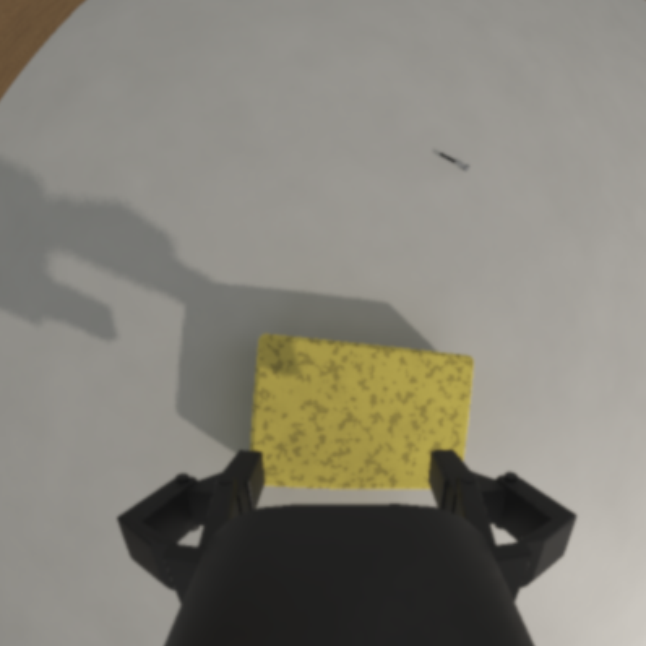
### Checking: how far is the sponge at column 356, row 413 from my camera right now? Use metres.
Approximately 0.182 m.

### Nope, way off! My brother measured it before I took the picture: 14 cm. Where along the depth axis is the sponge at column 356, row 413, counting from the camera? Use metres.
Based on your figure, 0.14 m.

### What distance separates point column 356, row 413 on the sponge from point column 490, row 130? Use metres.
It comes to 0.178 m.

